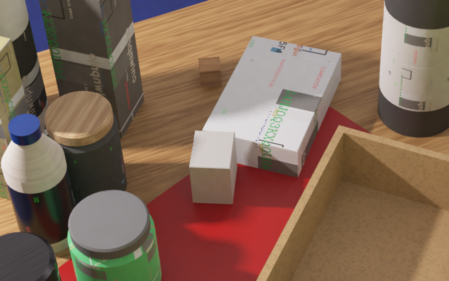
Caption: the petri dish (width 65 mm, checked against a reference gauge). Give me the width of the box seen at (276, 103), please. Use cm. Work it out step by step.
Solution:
Distance ≈ 124.0 cm
Opposite edges: (228, 81), (321, 122)
Size in the image = sqrt((321 - 228)^2 + (122 - 81)^2) = 102 px
Focal length ≈ 1110 px
Physical size = distance * size in the image / focal length = 124.0 * 102 / 1110 = 11.4 cm
